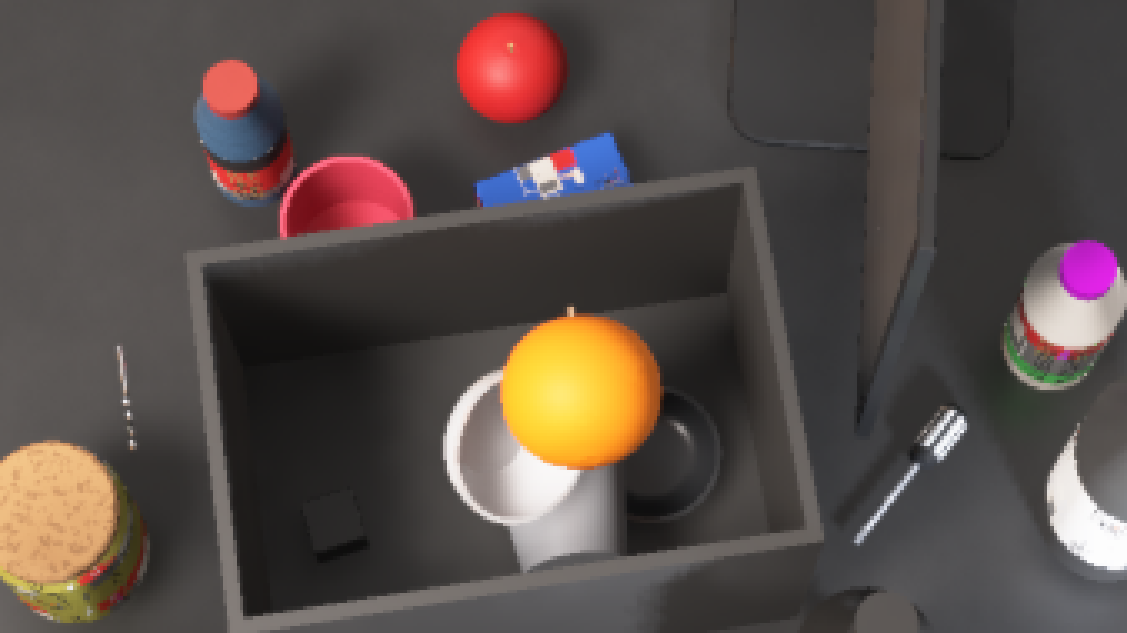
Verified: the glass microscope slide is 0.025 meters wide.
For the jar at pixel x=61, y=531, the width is 0.08 meters.
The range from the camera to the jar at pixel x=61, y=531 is 1.73 meters.
